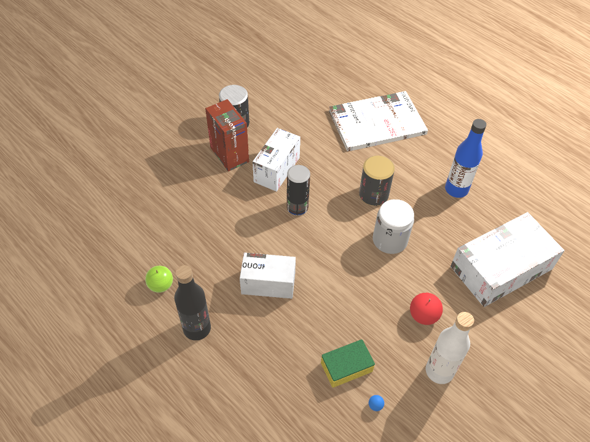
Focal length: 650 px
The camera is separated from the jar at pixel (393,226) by 143 cm.
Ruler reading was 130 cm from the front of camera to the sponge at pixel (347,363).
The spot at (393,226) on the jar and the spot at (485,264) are 21 cm apart.
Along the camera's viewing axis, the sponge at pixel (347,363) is 130 cm out.
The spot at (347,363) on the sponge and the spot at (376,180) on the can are 43 cm apart.
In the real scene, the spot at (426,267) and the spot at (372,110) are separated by 49 cm, point to point.
